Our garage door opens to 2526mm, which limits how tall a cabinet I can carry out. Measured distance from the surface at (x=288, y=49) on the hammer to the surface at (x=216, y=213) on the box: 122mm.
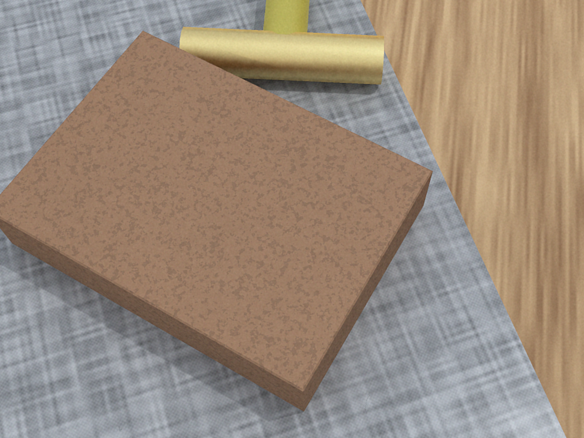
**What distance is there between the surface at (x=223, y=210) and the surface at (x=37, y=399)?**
134mm.

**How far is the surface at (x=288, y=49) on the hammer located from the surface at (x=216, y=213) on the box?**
122mm.

